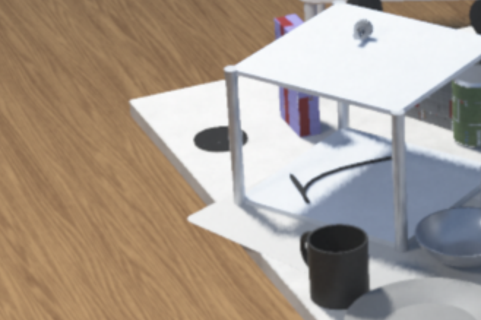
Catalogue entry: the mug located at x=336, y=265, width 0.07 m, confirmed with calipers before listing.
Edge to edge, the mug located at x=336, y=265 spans 0.07 m.
